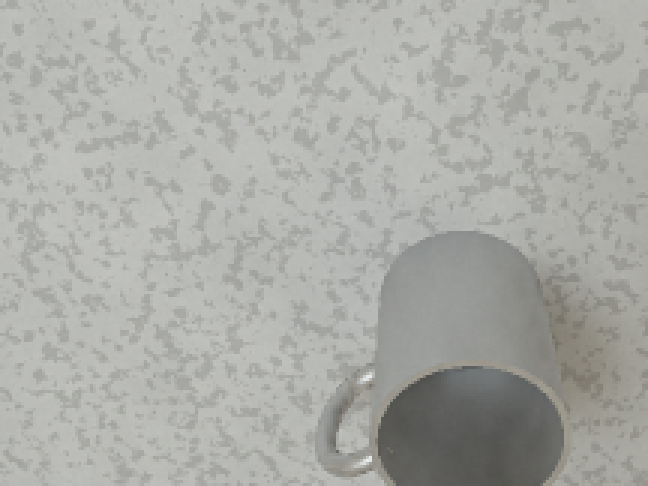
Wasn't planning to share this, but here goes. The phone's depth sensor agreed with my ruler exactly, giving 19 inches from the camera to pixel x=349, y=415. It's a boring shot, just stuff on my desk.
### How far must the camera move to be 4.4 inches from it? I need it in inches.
14.6 inches.

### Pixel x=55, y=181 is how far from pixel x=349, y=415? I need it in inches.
7 inches.

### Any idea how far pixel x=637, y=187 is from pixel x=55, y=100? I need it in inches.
9.9 inches.

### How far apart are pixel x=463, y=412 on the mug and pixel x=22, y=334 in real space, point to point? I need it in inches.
8.5 inches.

